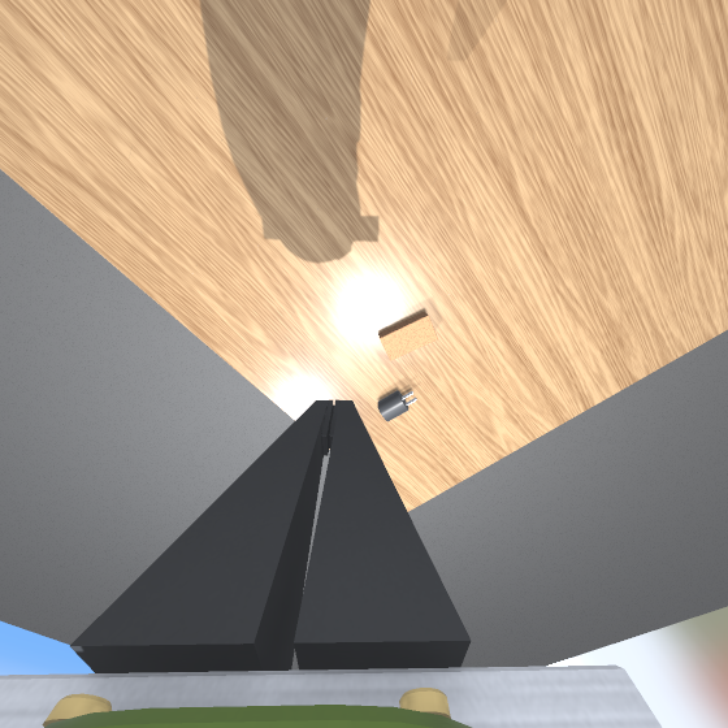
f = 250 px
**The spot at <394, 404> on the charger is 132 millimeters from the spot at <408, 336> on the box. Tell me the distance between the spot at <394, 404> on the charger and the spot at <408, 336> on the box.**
Straight line: 132 millimeters.

